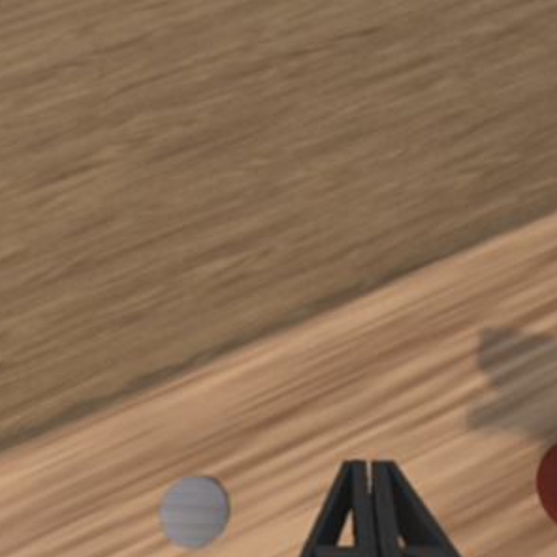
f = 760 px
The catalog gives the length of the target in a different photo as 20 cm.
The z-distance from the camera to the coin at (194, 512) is 26.3 cm.
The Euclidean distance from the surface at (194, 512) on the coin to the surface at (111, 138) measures 108.1 cm.
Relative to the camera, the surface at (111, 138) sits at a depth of 126.7 cm.
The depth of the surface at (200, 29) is 132.2 cm.
